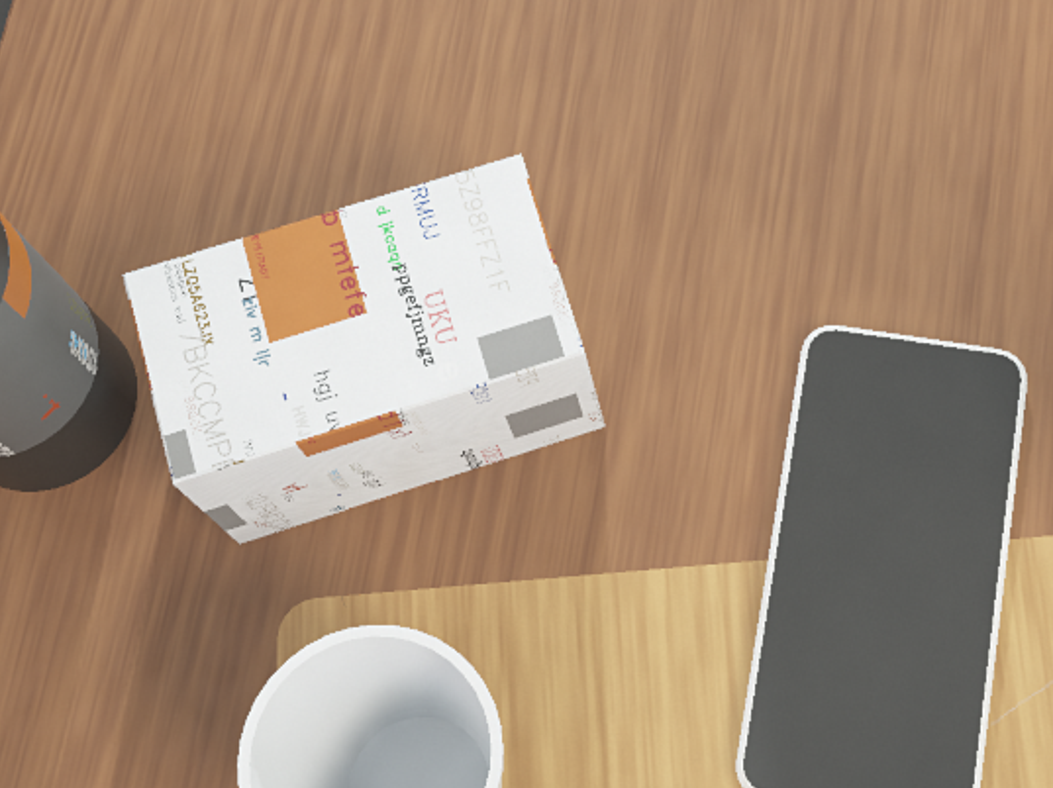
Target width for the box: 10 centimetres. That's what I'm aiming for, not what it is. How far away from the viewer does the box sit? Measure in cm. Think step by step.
Actual size ≈ 11.7 cm
Endpoints: (157, 416), (563, 291)
Size in the image = √((563 - 157)² + (416 - 291)²) = 425 px
Focal length ≈ 2020 px
Depth = focal length · actual size / size in the image = 2020 · 11.7 / 425 = 55.6 cm
